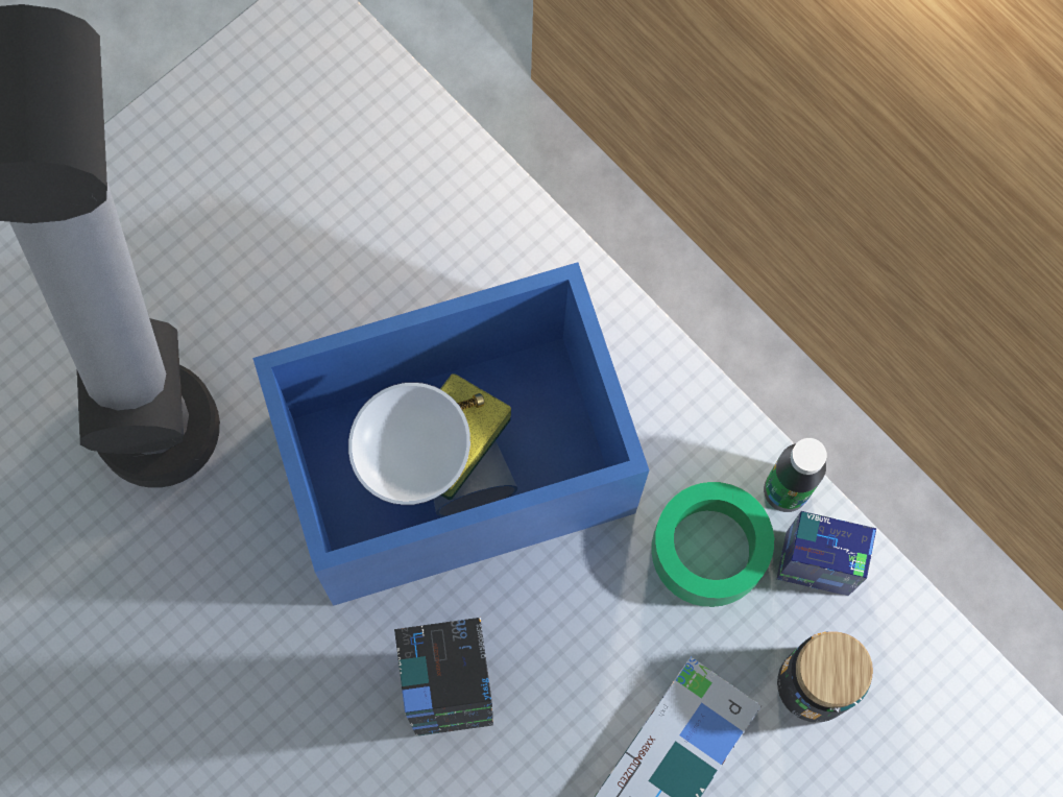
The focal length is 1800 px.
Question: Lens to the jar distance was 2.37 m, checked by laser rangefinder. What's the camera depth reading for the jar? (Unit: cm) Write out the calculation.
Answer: Distance = 237.0 cm (your figure)
No estimate is needed, so the answer is 237.0 cm.
